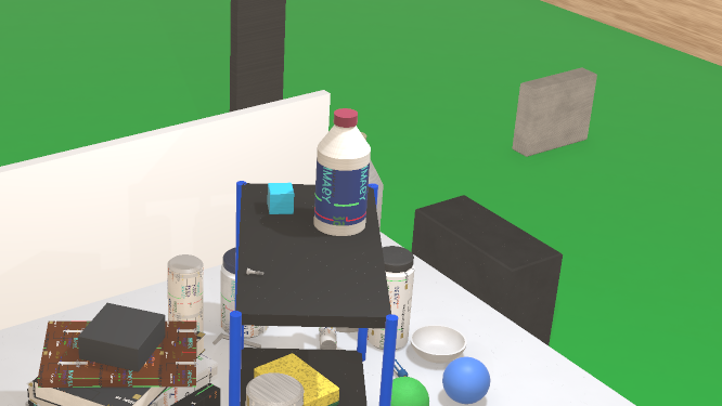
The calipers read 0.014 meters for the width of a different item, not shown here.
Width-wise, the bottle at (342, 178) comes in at 0.06 meters.
